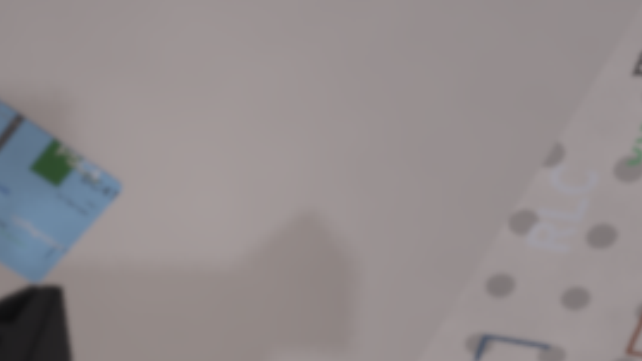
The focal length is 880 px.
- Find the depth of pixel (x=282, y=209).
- 29.3 cm
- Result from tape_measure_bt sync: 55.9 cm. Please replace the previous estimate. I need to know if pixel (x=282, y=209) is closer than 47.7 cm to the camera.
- no
